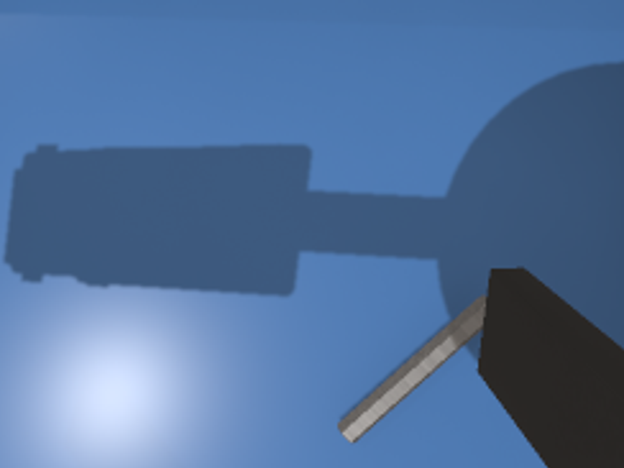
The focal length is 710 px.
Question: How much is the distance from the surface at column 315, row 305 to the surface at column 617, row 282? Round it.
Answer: roughly 6 centimeters

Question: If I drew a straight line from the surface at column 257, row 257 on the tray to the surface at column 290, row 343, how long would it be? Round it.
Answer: Approximately 2 centimeters.

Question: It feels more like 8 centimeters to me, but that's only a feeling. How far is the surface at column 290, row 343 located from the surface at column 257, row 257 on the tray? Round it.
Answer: Roughly 2 centimeters in a straight line.

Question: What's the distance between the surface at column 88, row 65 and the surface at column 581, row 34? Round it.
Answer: roughly 11 centimeters

